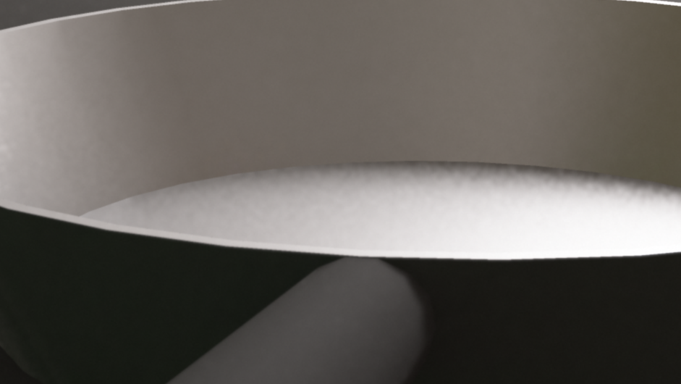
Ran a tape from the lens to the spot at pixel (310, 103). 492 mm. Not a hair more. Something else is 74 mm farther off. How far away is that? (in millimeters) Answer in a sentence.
That would be 566 mm.
